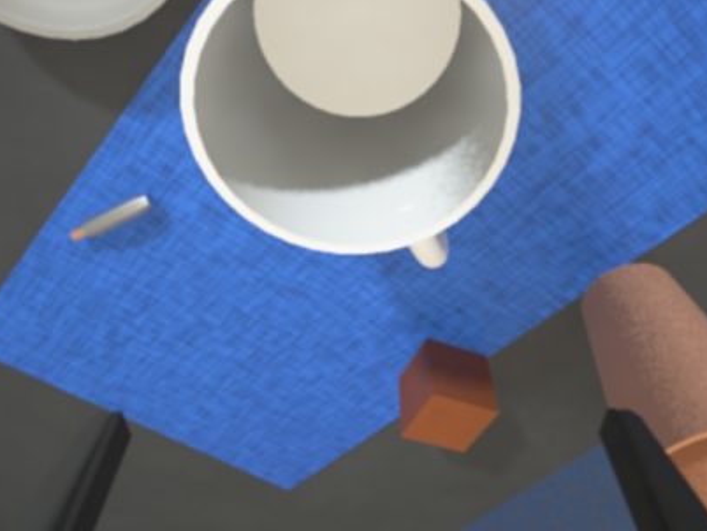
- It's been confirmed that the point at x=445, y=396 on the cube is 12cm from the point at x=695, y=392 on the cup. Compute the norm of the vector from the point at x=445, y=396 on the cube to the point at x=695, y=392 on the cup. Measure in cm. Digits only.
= 12
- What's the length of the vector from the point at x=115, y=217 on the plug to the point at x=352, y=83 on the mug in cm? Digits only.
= 13
